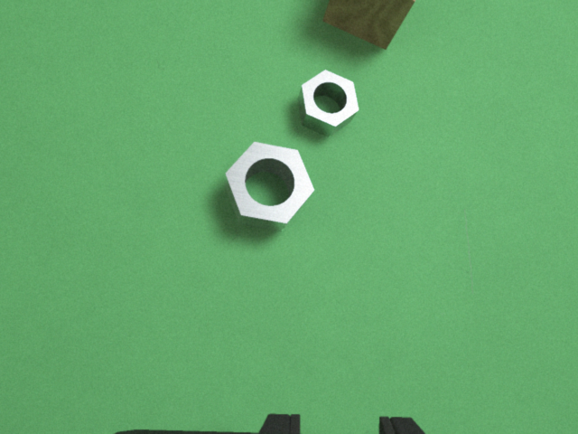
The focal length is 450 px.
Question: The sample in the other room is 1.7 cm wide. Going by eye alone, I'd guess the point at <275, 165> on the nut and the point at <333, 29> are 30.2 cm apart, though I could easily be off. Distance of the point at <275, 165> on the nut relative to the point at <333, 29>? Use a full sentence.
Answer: The point at <275, 165> on the nut and the point at <333, 29> are 6.7 cm apart.

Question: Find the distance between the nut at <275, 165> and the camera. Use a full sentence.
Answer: Along the camera's viewing axis, the nut at <275, 165> is 15.5 cm out.

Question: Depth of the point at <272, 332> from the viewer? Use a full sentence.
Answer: The range from the camera to the point at <272, 332> is 15 cm.

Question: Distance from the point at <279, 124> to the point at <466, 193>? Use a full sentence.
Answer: The Euclidean distance from the point at <466, 193> to the point at <279, 124> measures 7.6 cm.

